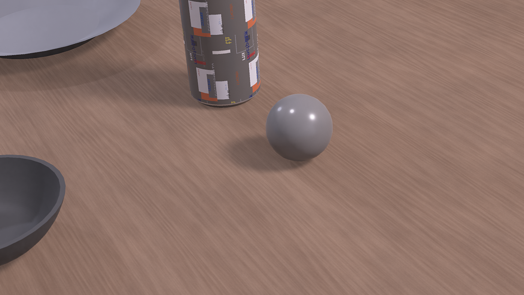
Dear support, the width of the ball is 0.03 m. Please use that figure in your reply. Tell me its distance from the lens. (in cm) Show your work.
Physical size ≈ 3.0 cm (your figure)
Edge pixels: (275, 151), (322, 104)
Size in pixels = √((322 − 275)² + (151 − 104)²) = 66 px
Focal length ≈ 760 px
Depth = focal length × physical size ÷ size in pixels = 760 × 3.0 ÷ 66 = 34.5 cm
